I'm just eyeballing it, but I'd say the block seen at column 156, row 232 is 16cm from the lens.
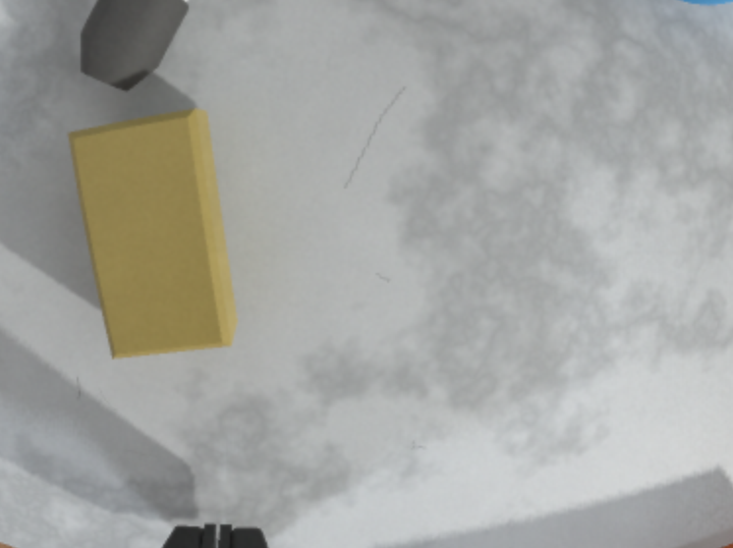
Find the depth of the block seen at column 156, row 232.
8.7cm
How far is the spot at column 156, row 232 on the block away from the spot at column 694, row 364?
12.2cm
